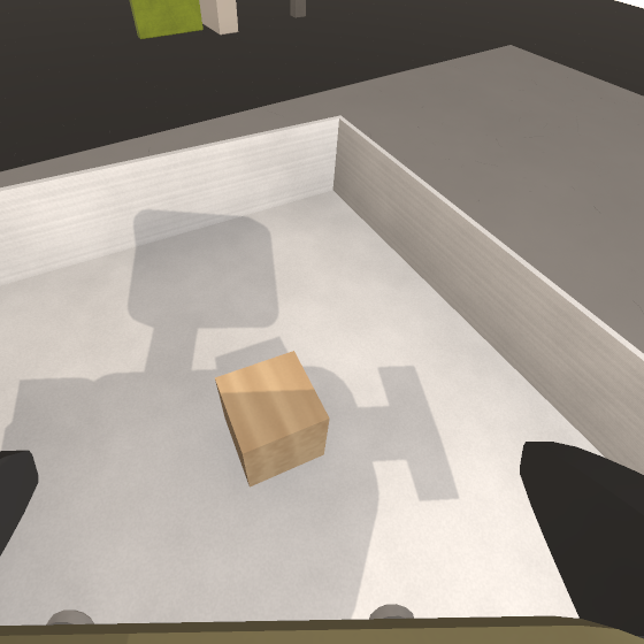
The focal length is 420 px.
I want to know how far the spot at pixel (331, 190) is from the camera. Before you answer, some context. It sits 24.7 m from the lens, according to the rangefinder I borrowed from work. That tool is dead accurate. 24.7 m can't be right. It looks like about 24.7 centimetres.
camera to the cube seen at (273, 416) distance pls 12.3 centimetres
